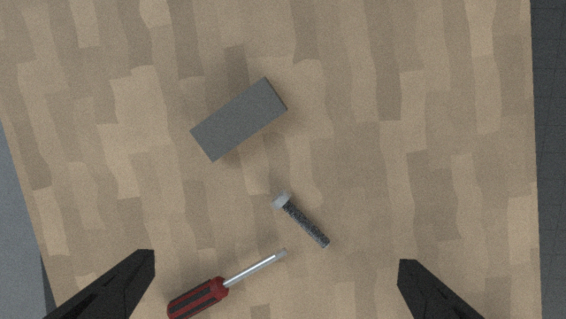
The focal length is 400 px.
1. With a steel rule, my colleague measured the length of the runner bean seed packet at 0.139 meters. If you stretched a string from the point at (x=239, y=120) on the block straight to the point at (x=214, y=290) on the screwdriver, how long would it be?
~0.147 meters
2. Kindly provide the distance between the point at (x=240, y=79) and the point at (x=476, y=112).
~0.19 meters
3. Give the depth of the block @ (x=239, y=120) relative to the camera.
~0.312 meters
